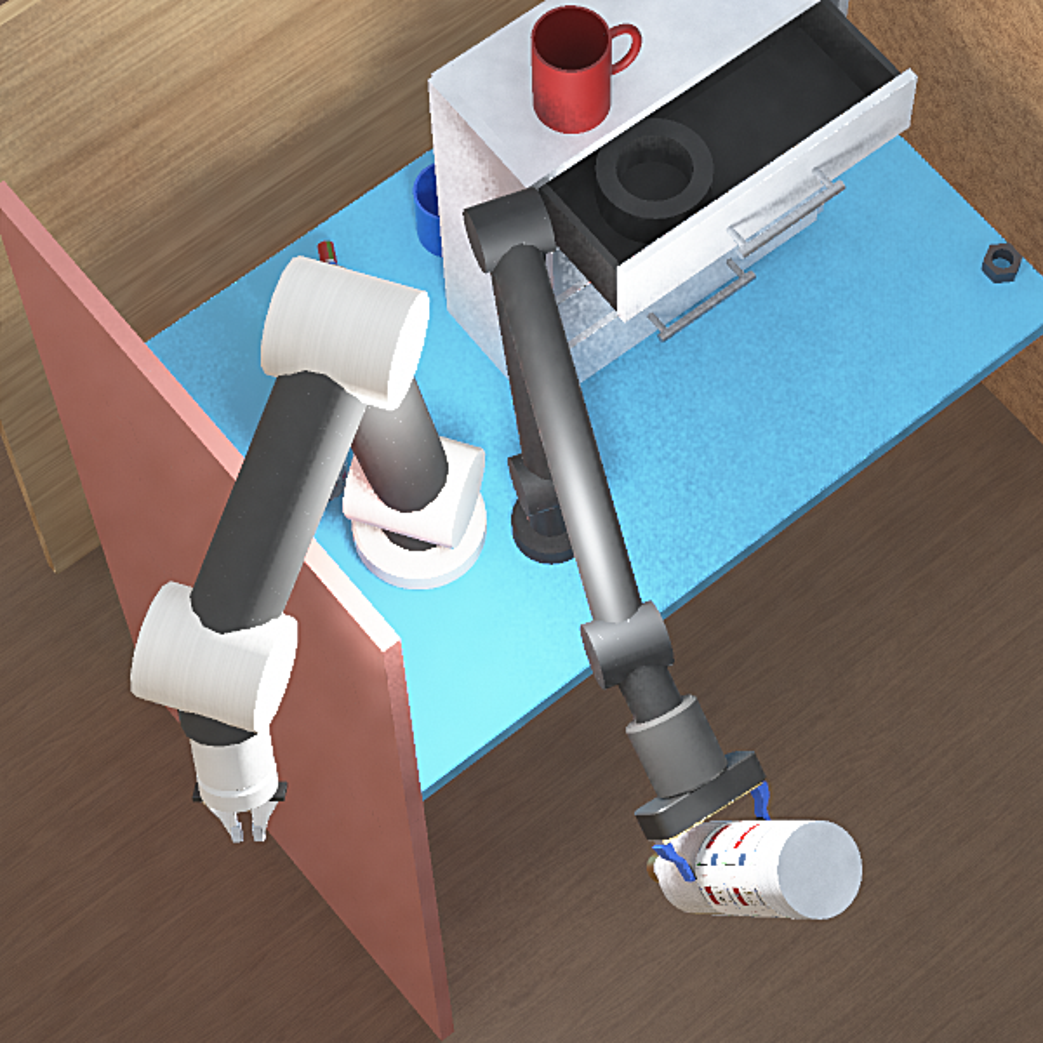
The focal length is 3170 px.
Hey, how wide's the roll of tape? 12 centimetres
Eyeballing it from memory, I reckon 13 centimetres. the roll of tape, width 12 centimetres
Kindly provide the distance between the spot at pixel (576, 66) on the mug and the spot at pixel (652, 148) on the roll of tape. 12 centimetres
